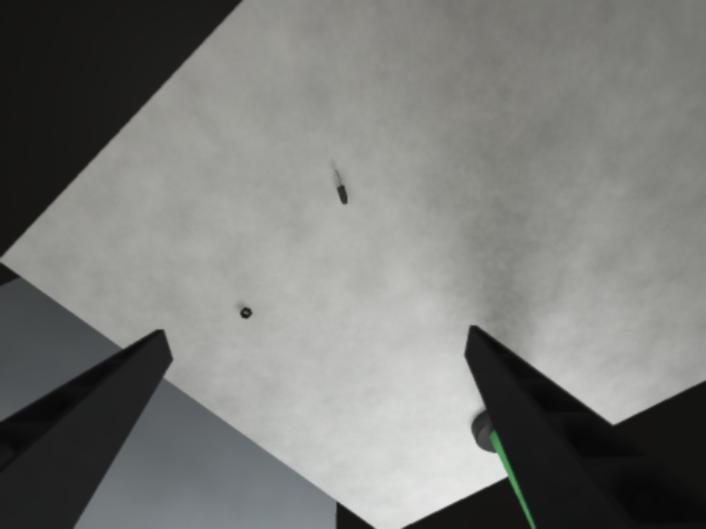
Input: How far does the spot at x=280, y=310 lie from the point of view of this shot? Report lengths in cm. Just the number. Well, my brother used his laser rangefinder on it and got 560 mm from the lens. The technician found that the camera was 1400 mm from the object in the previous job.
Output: 56
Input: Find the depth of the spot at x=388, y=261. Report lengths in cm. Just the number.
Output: 53.1
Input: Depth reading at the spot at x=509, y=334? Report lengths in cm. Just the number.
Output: 60.6
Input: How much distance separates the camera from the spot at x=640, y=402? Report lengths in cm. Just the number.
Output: 70.3
